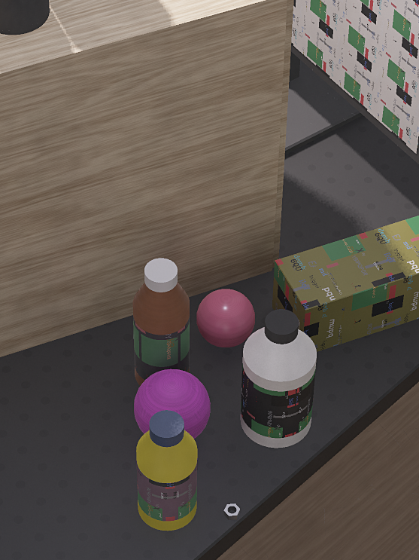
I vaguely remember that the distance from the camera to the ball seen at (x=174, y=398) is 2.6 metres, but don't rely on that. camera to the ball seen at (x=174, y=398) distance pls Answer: 1.69 metres.
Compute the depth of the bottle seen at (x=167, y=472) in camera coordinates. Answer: 1.61 metres.
